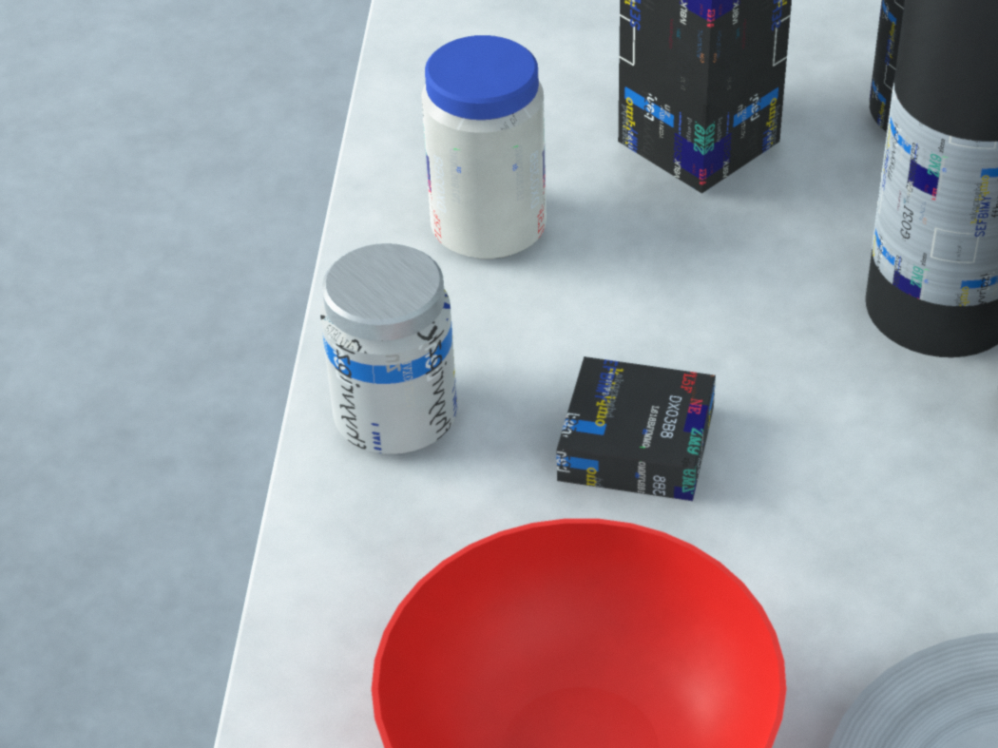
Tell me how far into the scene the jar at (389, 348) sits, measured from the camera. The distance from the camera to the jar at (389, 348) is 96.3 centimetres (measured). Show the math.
Depth ≈ 96.3 cm, as given
Answer: 96.3 cm
